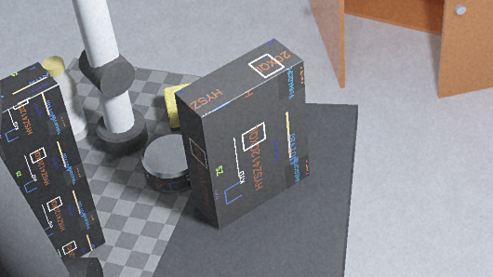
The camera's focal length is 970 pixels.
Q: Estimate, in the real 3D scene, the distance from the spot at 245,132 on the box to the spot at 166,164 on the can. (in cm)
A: 17.2 centimetres
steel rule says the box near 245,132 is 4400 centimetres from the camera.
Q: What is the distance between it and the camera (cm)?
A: That 4400 centimetres doesn't fit this picture. I'd estimate 119.8 centimetres.
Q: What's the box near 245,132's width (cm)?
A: 17.3 centimetres
